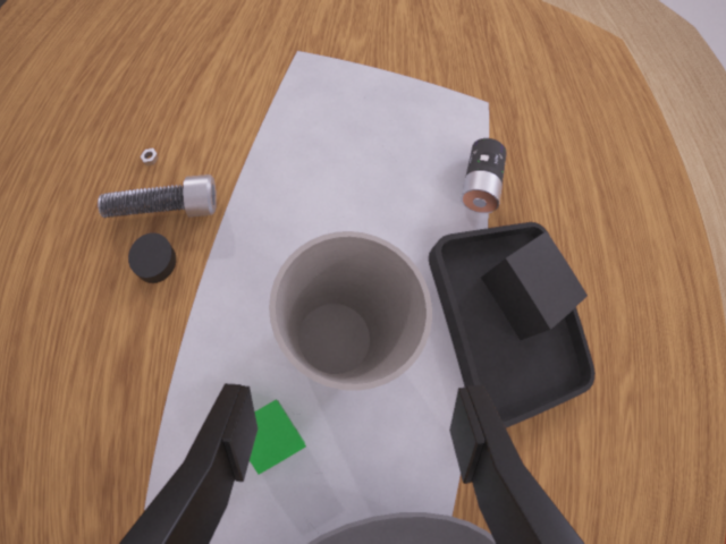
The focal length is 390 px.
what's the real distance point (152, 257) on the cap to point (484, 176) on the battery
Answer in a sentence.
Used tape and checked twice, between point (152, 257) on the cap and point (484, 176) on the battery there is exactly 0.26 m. I get 0.26 m.
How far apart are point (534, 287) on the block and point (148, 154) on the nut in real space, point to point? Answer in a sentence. I get 0.324 m.
